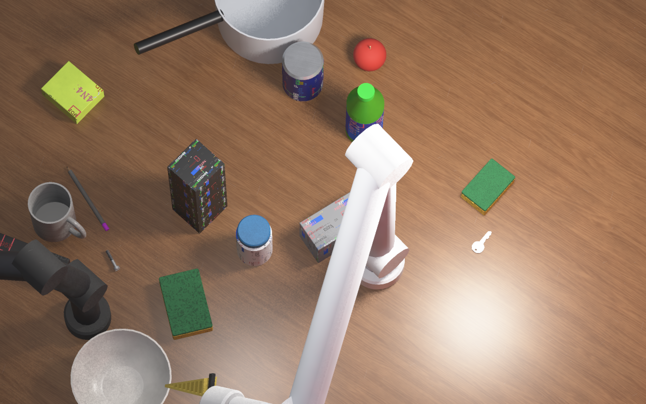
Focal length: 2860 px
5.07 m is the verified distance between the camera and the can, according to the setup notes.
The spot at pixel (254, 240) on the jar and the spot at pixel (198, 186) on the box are 0.16 m apart.
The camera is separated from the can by 5.07 m.
